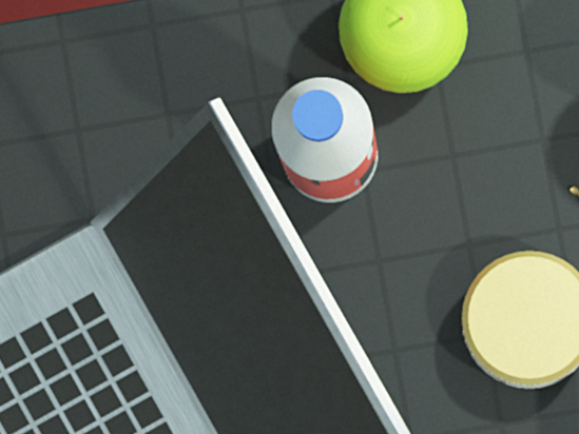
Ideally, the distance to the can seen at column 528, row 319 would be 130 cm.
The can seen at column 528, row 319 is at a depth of 255 cm.
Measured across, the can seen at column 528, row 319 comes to 9 cm.
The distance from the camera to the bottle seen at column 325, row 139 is 241 cm.
